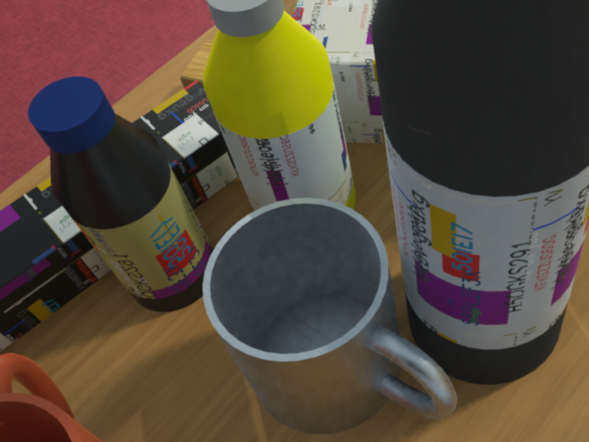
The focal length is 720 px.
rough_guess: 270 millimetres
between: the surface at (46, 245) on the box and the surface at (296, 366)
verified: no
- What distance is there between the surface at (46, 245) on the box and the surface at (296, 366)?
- Approx. 169 millimetres.
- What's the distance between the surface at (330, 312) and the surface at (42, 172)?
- Approx. 213 millimetres.
